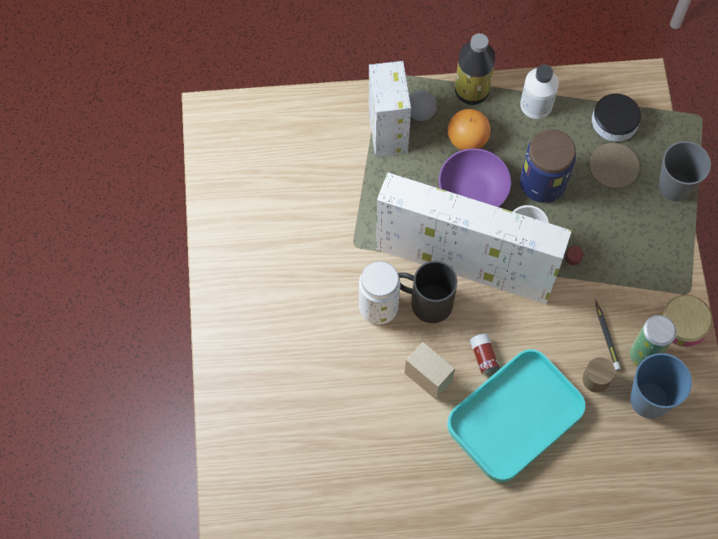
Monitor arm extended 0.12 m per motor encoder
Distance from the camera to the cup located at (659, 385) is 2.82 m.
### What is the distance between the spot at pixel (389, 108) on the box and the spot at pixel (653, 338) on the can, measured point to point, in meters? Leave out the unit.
0.71

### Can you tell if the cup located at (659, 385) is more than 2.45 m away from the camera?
yes

